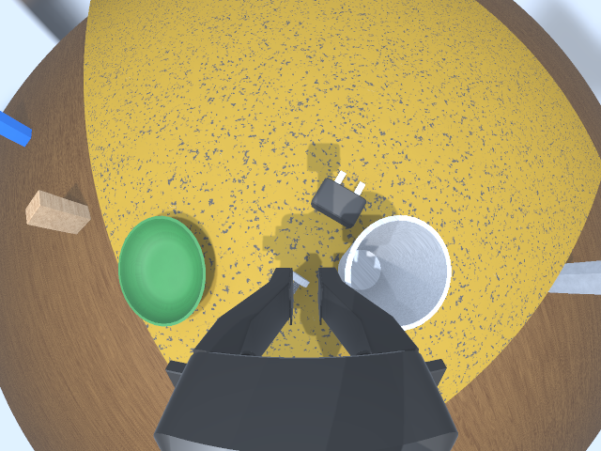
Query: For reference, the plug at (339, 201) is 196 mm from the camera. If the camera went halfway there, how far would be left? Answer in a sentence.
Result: Going by the figure you gave, it's 98 mm.
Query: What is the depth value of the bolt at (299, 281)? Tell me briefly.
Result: Depth: 191 mm.
